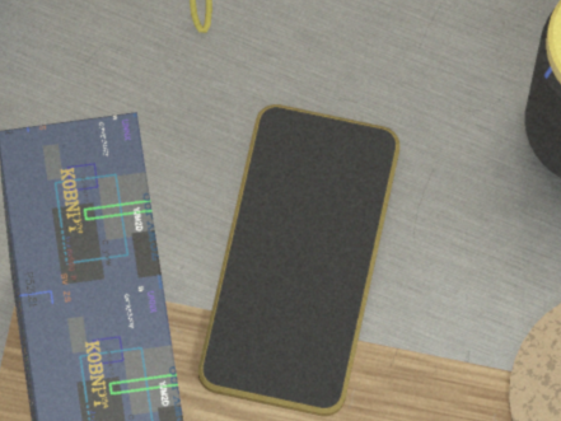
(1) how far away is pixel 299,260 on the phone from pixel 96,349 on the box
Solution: approximately 0.23 m
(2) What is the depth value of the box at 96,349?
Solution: approximately 2 m
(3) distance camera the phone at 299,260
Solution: approximately 2.21 m
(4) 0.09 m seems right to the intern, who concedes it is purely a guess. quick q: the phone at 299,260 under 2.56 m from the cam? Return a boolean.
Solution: true
